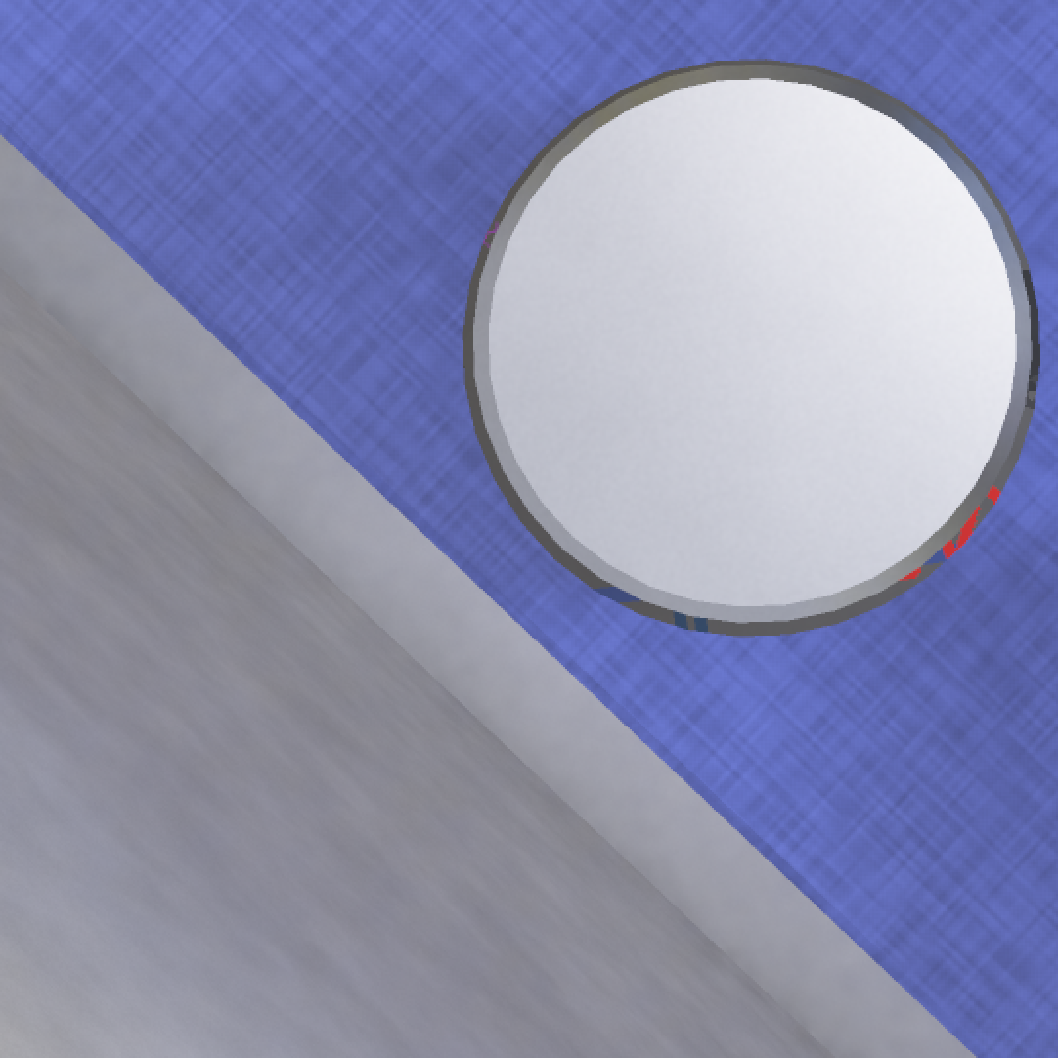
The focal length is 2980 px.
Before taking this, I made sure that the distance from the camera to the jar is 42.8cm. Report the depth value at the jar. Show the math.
Depth = 42.8 cm (given)
There's nothing to calculate: the depth is 42.8 cm.
